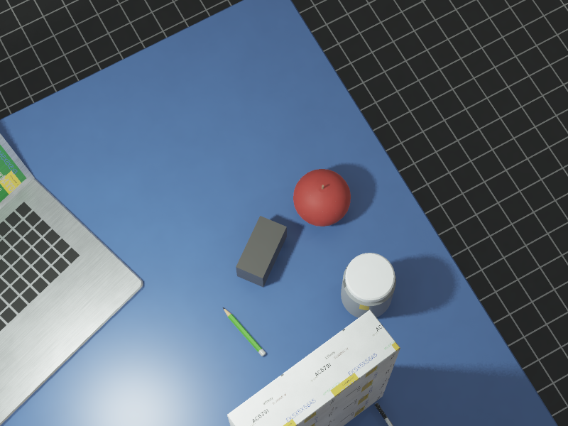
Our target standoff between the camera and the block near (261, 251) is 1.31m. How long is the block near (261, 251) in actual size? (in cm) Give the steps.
Distance from the camera ≈ 164.2 cm
Opposite edges: (247, 281), (274, 222)
Span in pixels = √((274 − 247)² + (281 − 222)²) = 65 px
Focal length ≈ 1230 px
Real span = distance from the camera × span in pixels ÷ focal length = 164.2 × 65 ÷ 1230 = 8.7 cm
